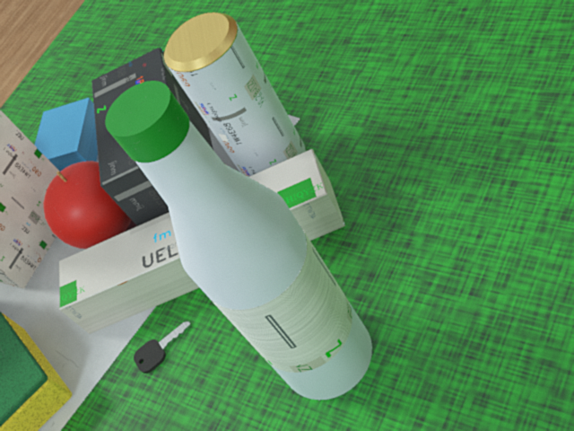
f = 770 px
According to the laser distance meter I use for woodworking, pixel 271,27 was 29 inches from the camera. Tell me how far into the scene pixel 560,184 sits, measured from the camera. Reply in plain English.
The z-distance from the camera to pixel 560,184 is 20 inches.

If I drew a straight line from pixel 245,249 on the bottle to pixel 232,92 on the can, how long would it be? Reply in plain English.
Going straight from pixel 245,249 on the bottle to pixel 232,92 on the can covers 7 inches.

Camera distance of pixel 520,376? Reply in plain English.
The distance between the lens and pixel 520,376 is 18 inches.

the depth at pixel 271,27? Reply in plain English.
Along the camera's viewing axis, pixel 271,27 is 29 inches out.

